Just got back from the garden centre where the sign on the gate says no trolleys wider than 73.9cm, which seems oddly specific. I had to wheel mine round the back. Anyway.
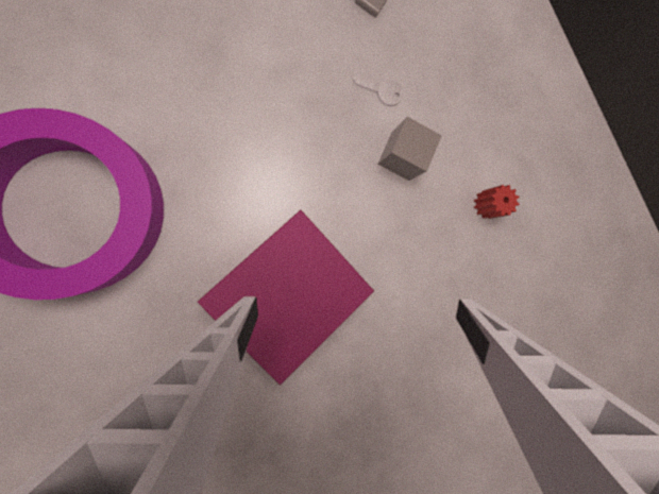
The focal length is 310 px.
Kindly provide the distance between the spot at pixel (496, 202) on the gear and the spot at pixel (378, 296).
approx. 11.5cm

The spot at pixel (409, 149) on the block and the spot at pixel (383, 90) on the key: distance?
approx. 6cm

